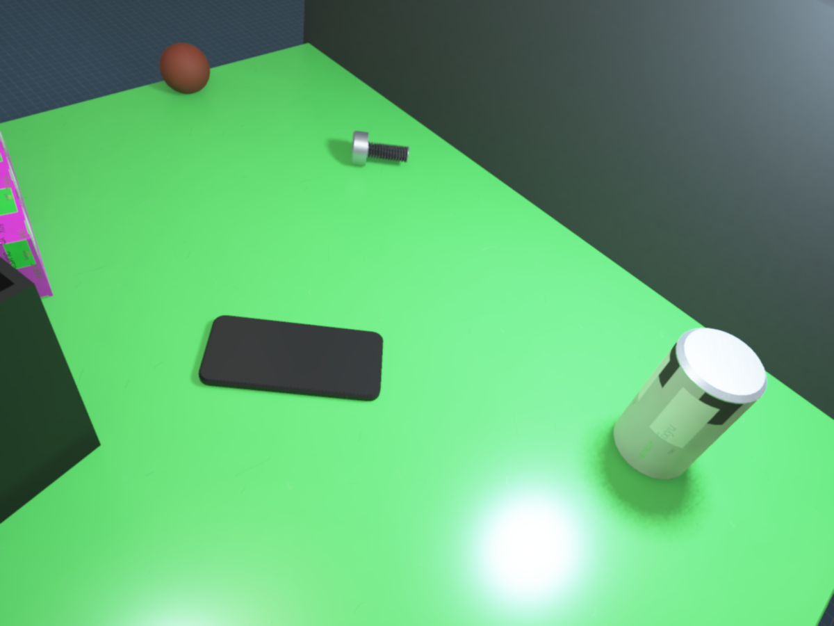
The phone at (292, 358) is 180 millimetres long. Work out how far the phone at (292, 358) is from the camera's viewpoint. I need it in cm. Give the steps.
Actual size ≈ 18.0 cm (as stated)
Edges: (205, 349), (381, 366)
Size in the image = √((381 − 205)² + (366 − 349)²) = 177 px
Focal length ≈ 630 px
Distance = focal length × actual size ÷ size in the image = 630 × 18.0 ÷ 177 = 64.1 cm
